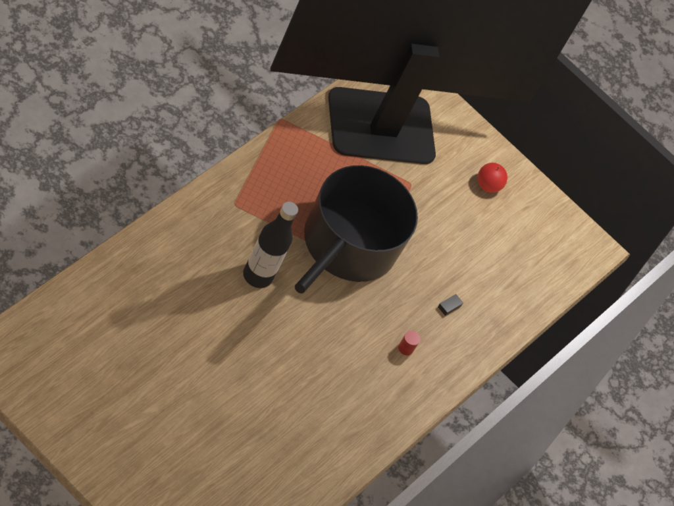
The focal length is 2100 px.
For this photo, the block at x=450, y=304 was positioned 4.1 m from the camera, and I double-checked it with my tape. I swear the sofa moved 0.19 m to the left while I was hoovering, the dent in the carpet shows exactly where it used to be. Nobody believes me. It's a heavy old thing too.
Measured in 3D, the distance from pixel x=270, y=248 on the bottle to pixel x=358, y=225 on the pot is 0.3 m.
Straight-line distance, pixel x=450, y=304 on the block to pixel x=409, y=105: 0.42 m.
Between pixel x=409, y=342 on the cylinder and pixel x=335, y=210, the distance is 0.33 m.
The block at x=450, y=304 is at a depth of 4.1 m.
